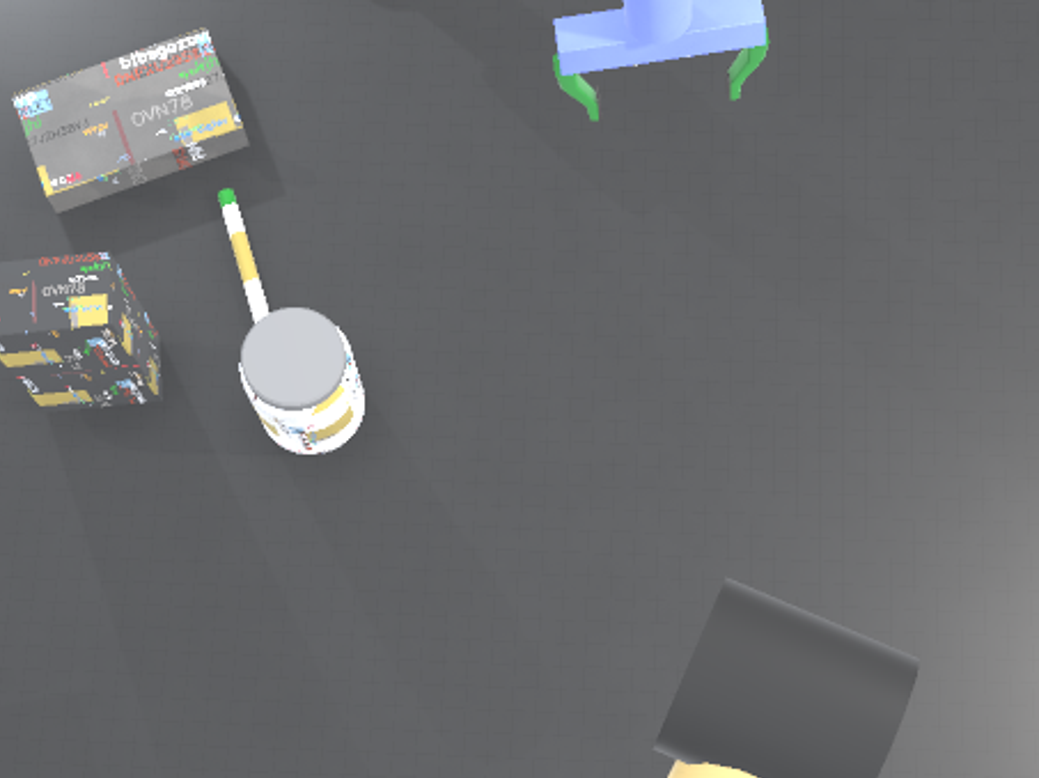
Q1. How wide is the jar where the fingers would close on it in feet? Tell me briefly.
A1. The width of the jar is 0.3 feet.

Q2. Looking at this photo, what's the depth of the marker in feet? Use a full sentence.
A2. The range from the camera to the marker is 5.1 feet.

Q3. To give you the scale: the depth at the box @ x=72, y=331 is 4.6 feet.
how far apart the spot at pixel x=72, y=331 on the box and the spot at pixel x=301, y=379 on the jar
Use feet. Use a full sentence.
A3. From the spot at pixel x=72, y=331 on the box to the spot at pixel x=301, y=379 on the jar it is 0.6 feet.

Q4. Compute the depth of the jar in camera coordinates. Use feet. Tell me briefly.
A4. The jar is at a depth of 4.7 feet.

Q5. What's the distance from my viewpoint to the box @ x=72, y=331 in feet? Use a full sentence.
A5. The box @ x=72, y=331 has a depth from the camera of 4.6 feet.

